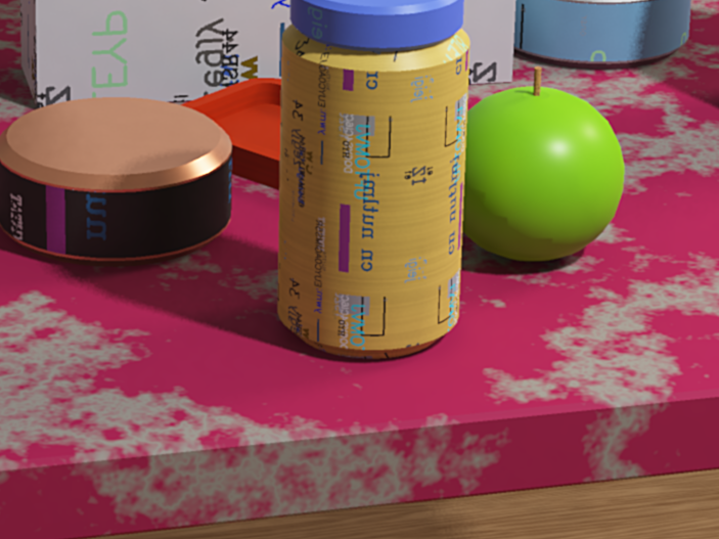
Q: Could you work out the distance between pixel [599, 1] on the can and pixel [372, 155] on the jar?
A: 12.1 inches
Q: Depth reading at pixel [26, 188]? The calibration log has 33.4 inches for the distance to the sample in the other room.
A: 41.6 inches
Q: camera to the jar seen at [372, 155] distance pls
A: 37.9 inches
